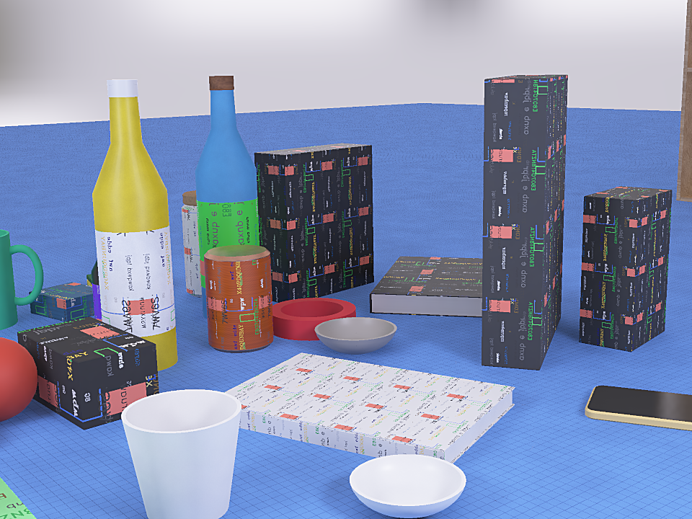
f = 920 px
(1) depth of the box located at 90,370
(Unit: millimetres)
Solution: 811
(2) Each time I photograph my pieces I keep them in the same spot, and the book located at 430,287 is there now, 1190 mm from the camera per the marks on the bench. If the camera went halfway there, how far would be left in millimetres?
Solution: 595
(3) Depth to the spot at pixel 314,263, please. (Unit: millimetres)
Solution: 1245
